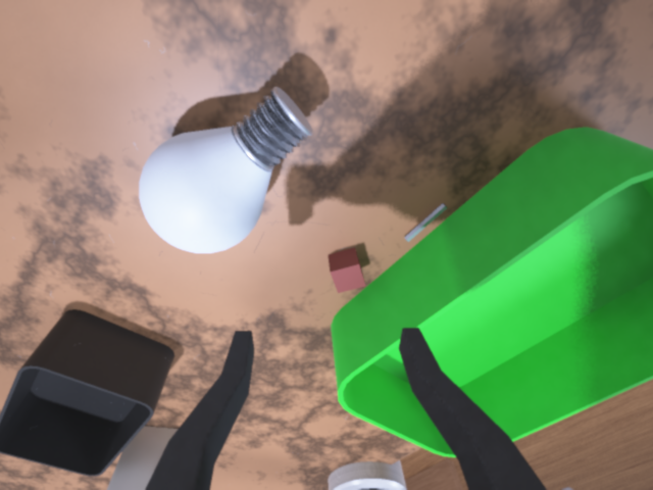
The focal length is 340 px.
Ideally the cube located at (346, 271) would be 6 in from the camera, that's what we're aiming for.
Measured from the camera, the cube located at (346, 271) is 8 in away.
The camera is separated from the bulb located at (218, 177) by 5 in.
